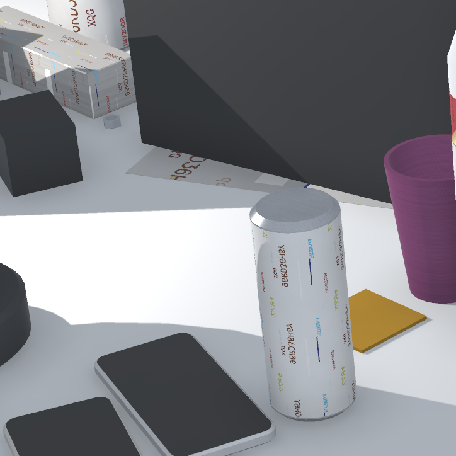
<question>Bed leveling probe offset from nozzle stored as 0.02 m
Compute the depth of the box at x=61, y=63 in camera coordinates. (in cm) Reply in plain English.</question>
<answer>Looks like 180 cm.</answer>
